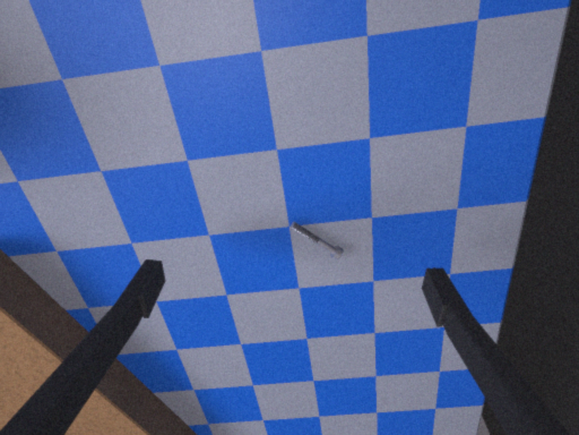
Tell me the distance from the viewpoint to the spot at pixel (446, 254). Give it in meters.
0.173
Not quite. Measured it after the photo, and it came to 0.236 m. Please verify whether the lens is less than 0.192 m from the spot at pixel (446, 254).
no
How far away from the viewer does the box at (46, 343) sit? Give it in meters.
0.241
